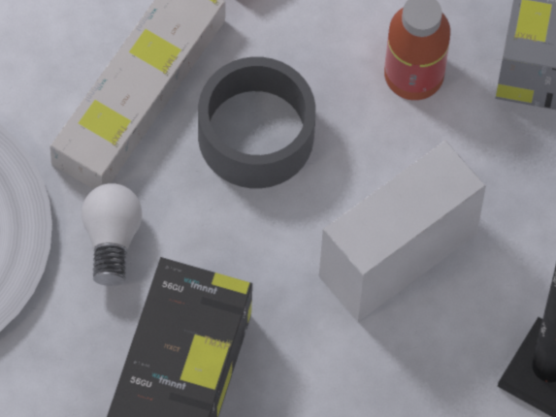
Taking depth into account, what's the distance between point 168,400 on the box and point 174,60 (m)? 0.3
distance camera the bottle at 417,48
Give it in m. 2.99
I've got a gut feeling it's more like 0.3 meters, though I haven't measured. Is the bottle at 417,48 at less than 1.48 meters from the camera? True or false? false
